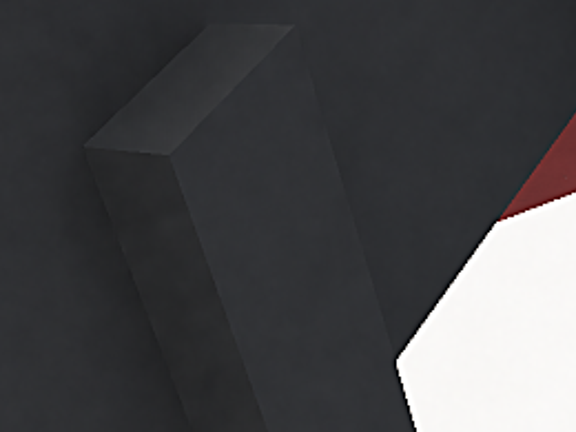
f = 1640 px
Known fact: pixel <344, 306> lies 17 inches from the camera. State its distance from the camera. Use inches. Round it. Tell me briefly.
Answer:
Depth: 17 inches.
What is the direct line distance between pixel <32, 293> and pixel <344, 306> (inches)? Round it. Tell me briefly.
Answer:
I get 4 inches.
